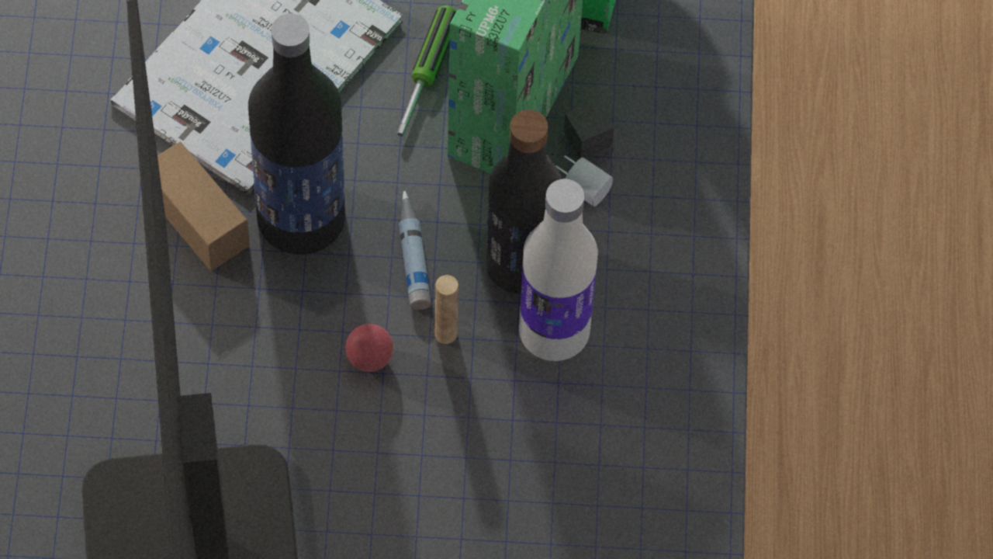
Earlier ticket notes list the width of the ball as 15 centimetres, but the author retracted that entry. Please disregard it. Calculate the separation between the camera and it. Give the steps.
Physical size: about 3.9 cm
Edge pixels: (346, 347), (392, 347)
Size in the image = 392 - 346 = 46 px
Focal length: about 3460 px
Distance = focal length * physical size / size in the image = 3460 * 3.9 / 46 = 293.3 cm
